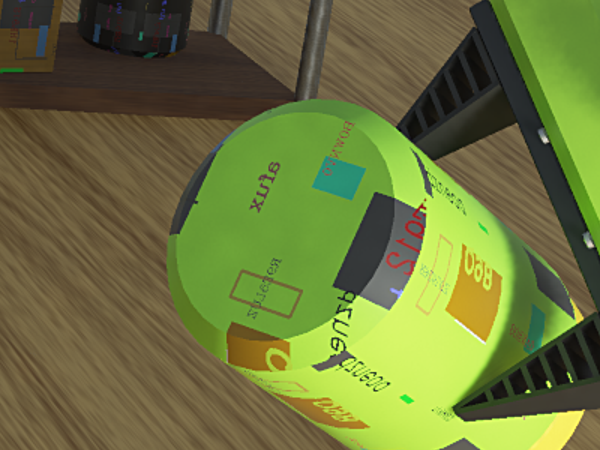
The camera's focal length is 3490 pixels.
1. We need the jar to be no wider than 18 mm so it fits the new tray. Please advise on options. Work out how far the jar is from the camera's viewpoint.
Approximately 861 mm.
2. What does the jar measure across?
That'd be about 72 mm.
